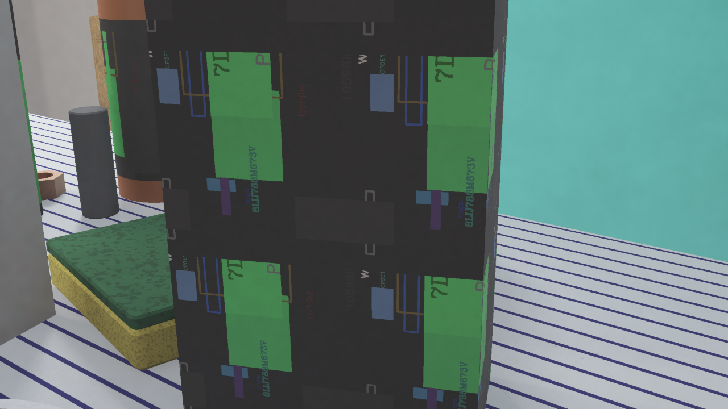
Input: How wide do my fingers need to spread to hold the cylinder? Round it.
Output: Maybe 2 centimetres.
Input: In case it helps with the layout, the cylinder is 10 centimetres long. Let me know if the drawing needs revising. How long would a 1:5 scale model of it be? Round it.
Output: That comes to 2 centimetres.
